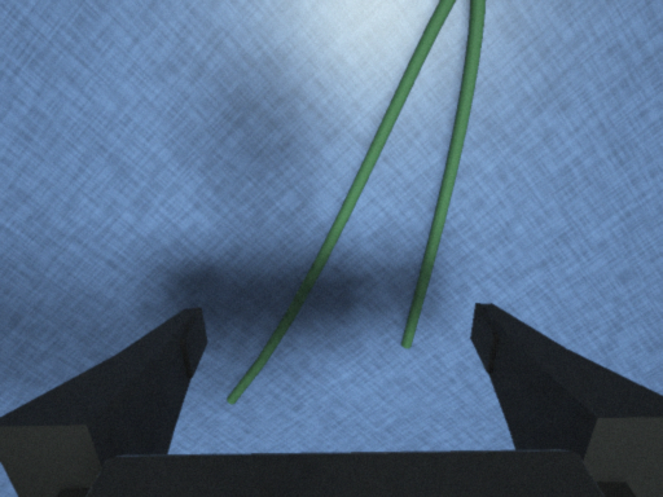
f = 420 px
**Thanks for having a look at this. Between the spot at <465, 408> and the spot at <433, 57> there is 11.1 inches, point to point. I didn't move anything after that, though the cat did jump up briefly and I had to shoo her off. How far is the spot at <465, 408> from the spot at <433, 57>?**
11.1 inches

